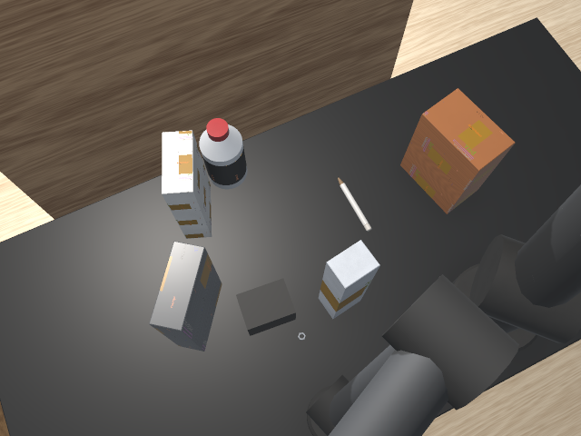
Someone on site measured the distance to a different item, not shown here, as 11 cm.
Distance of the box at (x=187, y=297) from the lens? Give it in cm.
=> about 60.9 cm
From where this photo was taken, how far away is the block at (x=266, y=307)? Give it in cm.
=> about 73.1 cm
